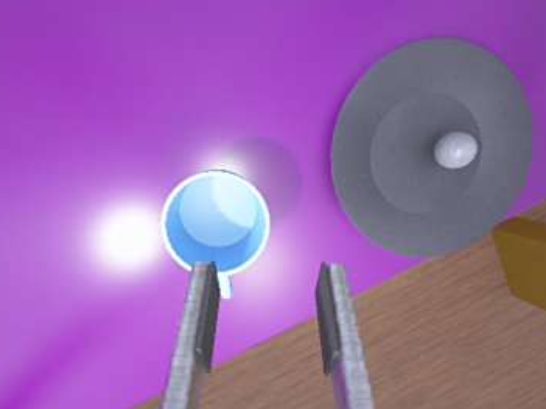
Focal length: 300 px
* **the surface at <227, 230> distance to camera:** 33.8 centimeters
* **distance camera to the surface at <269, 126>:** 33.4 centimeters
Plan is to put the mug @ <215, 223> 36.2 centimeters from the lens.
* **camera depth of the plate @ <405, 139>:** 35.7 centimeters
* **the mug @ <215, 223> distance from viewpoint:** 33.5 centimeters
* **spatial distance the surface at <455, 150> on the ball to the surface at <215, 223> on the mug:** 27 centimeters
